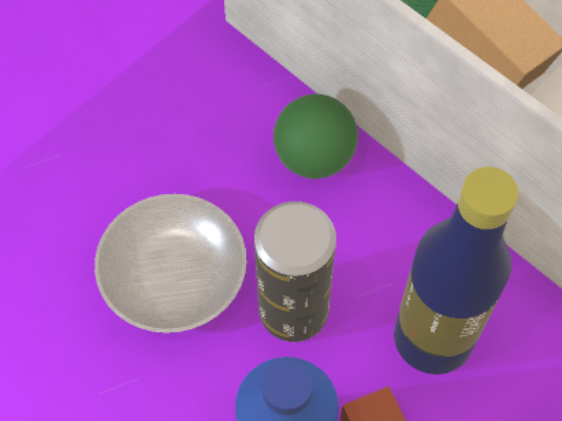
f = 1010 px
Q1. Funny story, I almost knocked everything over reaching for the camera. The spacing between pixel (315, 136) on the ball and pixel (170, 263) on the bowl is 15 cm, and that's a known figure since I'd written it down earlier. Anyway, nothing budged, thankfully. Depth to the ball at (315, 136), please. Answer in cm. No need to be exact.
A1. Seen from the camera, the ball at (315, 136) lies at a depth of 77 cm.

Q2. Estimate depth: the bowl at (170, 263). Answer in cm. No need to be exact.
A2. The camera sees the bowl at (170, 263) at a depth of 79 cm.

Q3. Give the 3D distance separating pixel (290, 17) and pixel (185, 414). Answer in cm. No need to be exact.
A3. The vector from pixel (290, 17) to pixel (185, 414) has a length of 32 cm.

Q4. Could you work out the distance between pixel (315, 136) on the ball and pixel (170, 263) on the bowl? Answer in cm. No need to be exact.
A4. Going straight from pixel (315, 136) on the ball to pixel (170, 263) on the bowl covers 15 cm.

